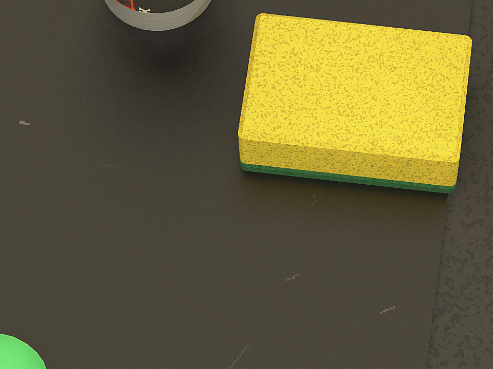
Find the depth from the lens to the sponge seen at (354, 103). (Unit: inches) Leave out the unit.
34
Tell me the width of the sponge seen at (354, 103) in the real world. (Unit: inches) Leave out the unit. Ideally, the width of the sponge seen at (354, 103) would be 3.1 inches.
3.4
